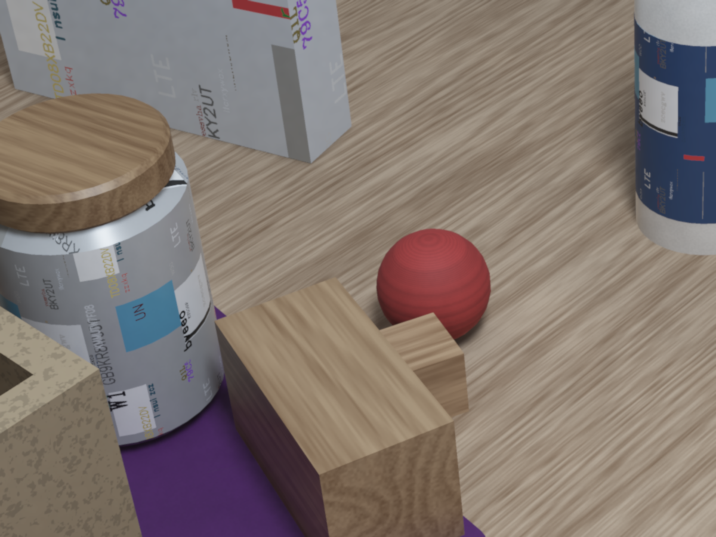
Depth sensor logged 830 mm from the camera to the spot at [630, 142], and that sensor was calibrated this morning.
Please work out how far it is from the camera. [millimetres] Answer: 830
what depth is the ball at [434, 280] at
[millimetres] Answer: 683
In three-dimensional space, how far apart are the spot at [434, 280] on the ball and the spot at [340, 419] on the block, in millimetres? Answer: 109
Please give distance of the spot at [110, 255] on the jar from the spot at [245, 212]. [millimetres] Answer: 201
